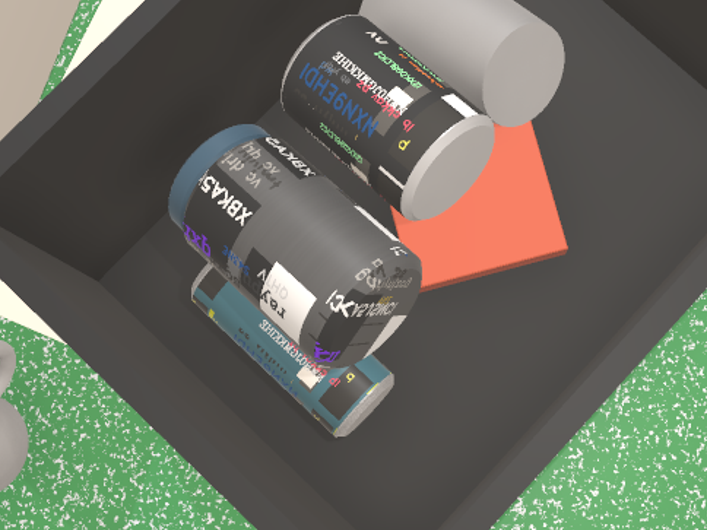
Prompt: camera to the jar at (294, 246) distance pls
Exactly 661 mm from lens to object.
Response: 661 mm

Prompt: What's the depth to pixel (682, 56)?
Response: 786 mm

